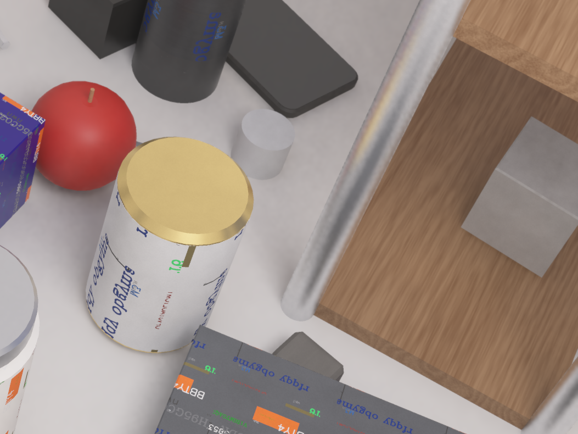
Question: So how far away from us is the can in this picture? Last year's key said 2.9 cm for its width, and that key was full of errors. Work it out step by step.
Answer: Real span ≈ 7.2 cm
Opposite edges: (103, 222), (229, 267)
Span in pixels = sqrt((229 - 103)^2 + (267 - 222)^2) = 134 px
Focal length ≈ 1440 px
Distance from the camera = focal length * real span / span in pixels = 1440 * 7.2 / 134 = 77.4 cm
